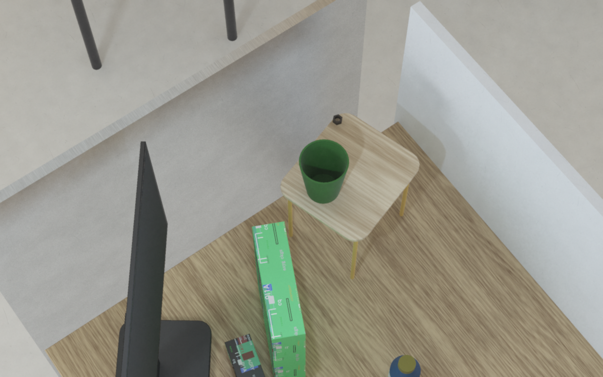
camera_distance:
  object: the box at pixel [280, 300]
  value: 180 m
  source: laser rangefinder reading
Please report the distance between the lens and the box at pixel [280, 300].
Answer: That 180 m doesn't fit this picture. I'd estimate 183 centimetres.
